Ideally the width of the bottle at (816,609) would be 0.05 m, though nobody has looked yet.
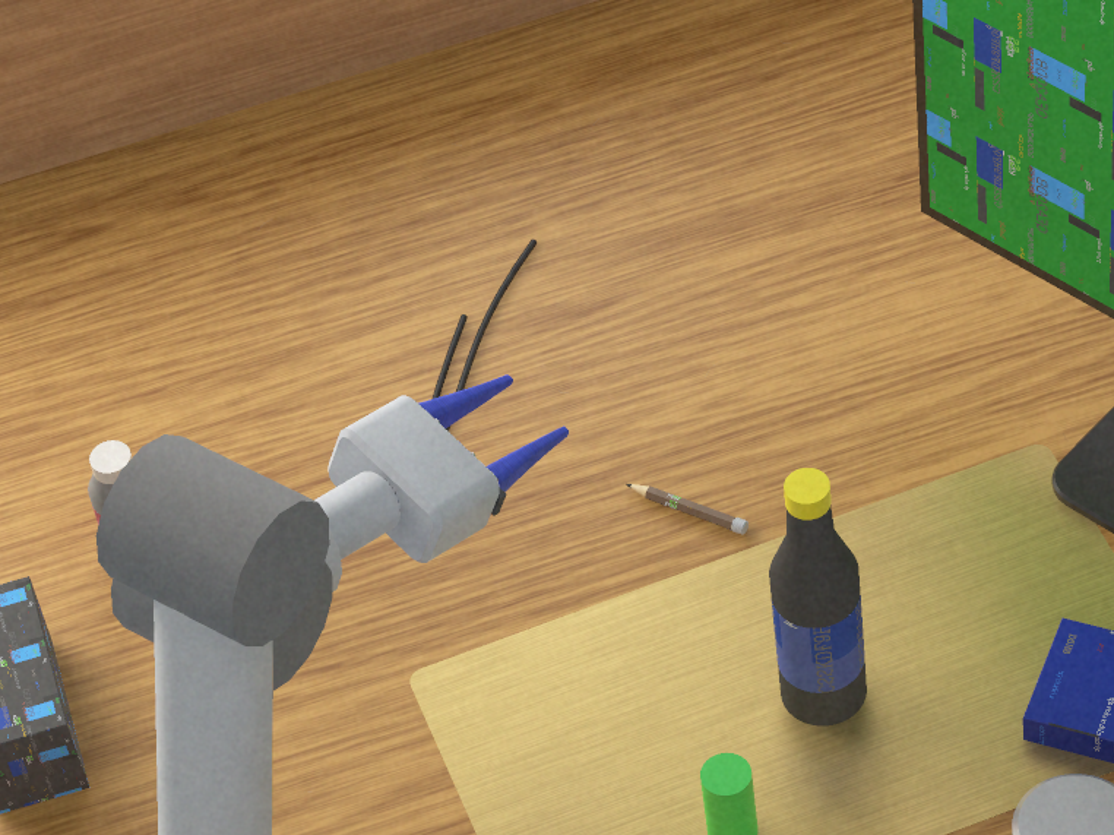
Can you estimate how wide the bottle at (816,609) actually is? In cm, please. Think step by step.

Depth ≈ 253.7 cm
Edge pixels: (772, 600), (860, 593)
Size in the image = √((860 − 772)² + (600 − 593)²) = 88 px
Focal length ≈ 3800 px
Real size = depth × size in the image / focal length = 253.7 × 88 / 3800 = 5.9 cm
